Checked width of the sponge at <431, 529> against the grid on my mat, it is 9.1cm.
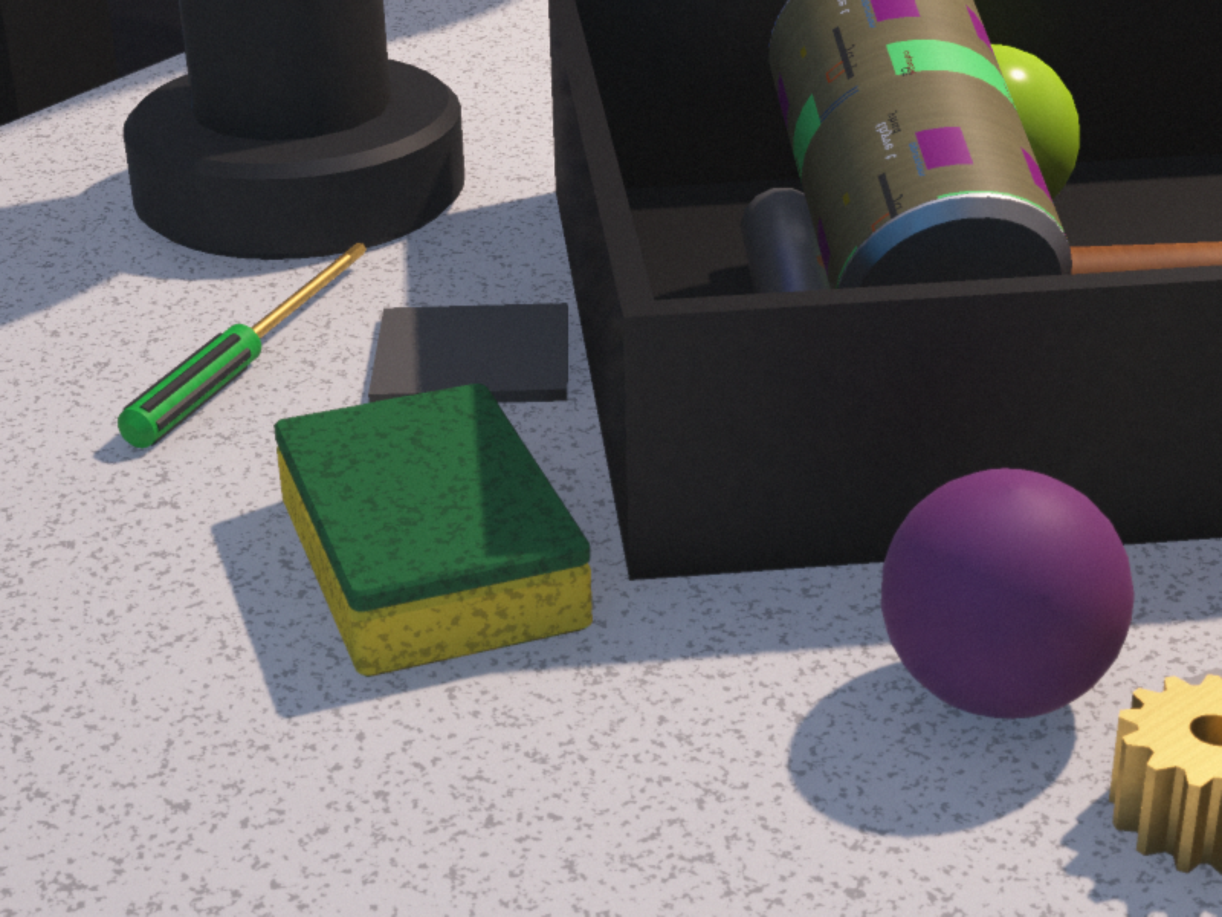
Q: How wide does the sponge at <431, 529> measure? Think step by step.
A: Real span ~ 9.1 cm (your figure)
There's nothing to calculate: the width is 9.1 cm.
